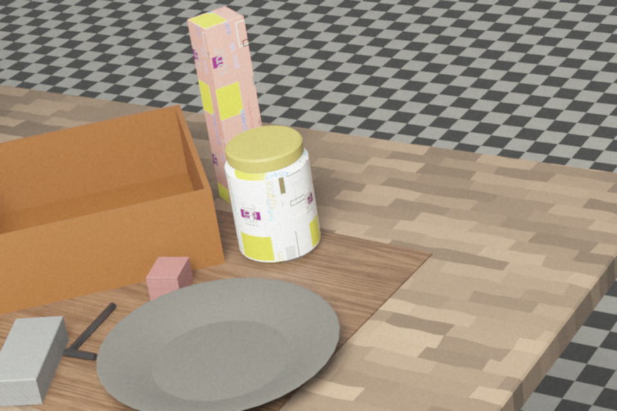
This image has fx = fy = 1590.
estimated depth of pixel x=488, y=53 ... 3.6 metres
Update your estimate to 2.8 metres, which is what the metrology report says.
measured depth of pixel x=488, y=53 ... 2.8 metres
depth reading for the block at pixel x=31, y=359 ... 1.1 metres
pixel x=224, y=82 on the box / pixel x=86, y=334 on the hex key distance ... 0.2 metres
